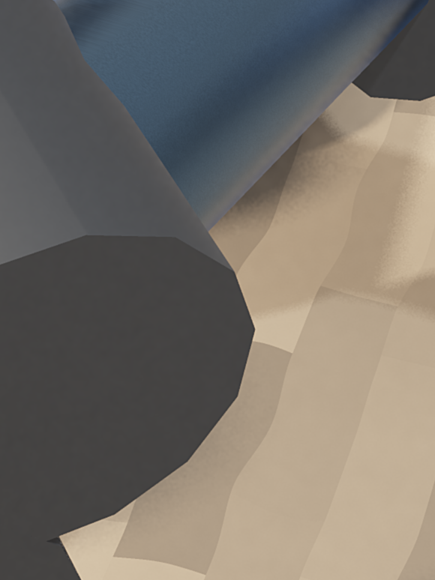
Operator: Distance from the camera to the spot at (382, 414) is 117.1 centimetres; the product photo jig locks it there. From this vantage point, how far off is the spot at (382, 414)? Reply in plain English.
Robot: The z-distance from the camera to the spot at (382, 414) is 117.1 centimetres.
